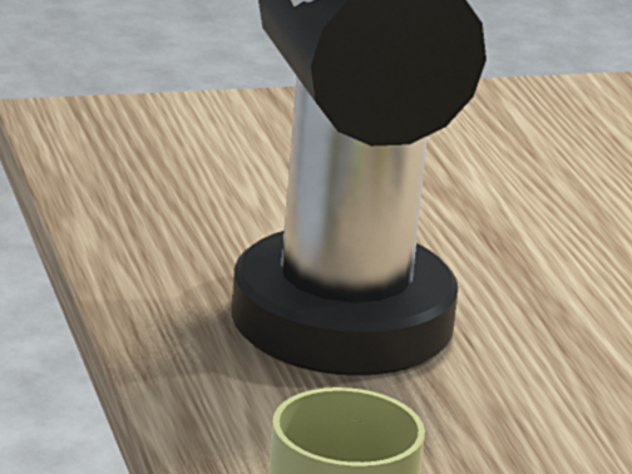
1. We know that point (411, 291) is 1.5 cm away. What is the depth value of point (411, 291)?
That 1.5 cm doesn't fit this picture. I'd estimate 1.52 metres.
